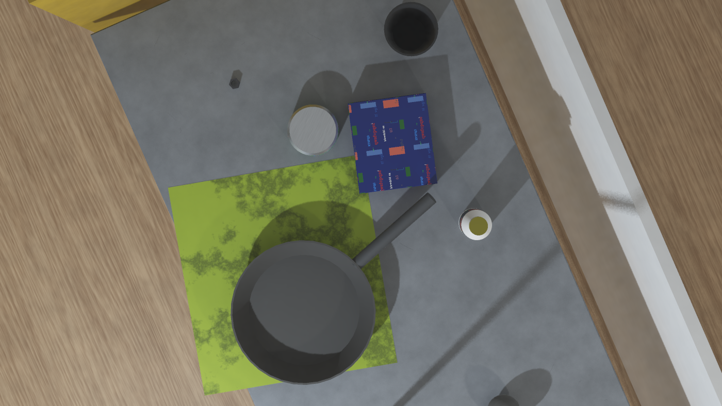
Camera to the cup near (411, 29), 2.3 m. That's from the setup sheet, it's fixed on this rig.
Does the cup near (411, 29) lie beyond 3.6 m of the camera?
No.
